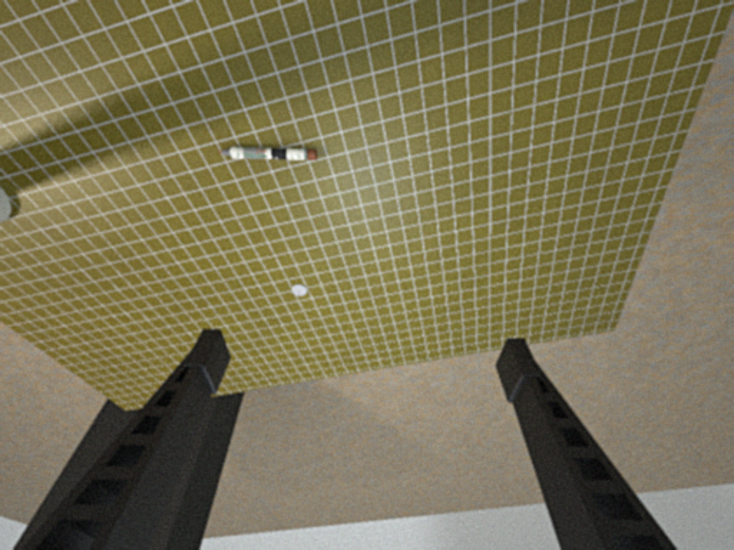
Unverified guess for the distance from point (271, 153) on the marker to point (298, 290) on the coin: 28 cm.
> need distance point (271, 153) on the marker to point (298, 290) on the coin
about 21.1 cm
